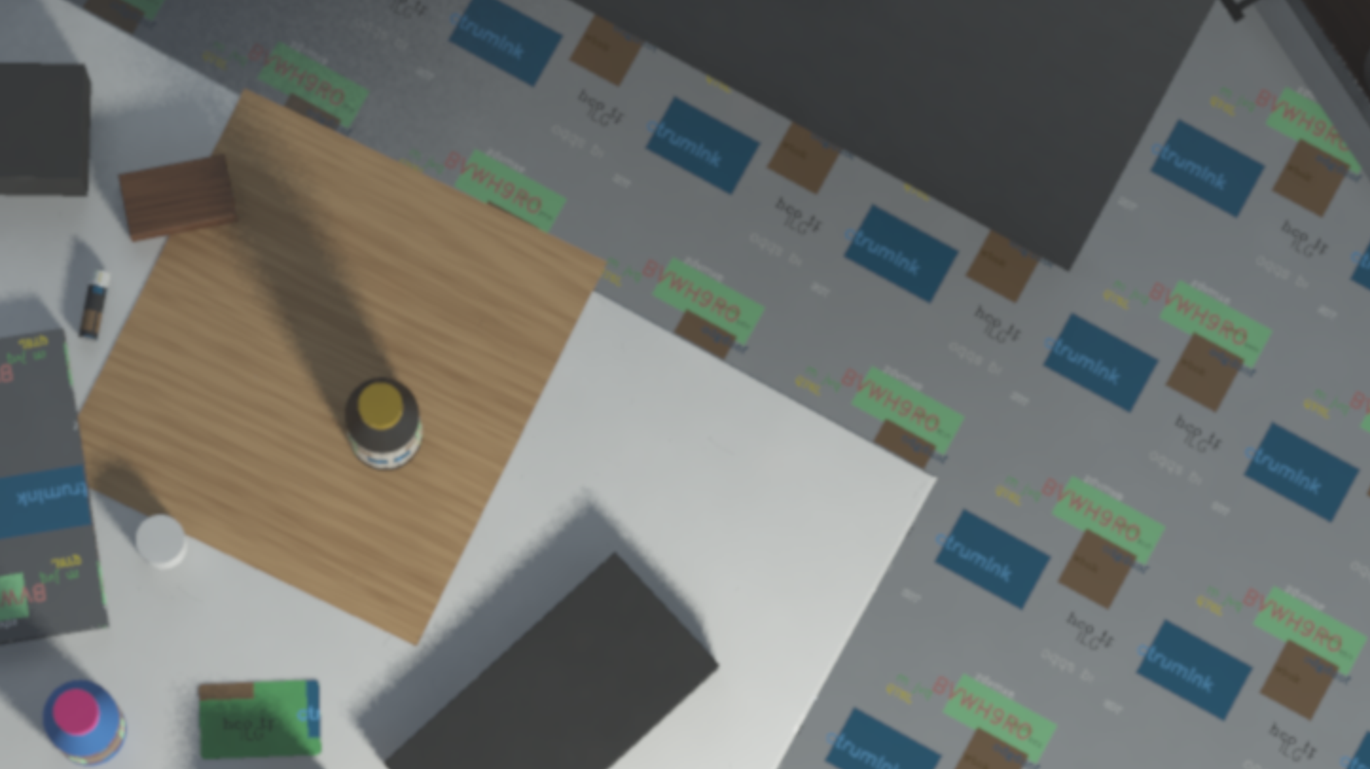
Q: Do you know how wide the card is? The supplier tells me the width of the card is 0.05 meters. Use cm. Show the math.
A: Physical size = 5.0 cm (as stated)
No estimate is needed, so the answer is 5.0 cm.
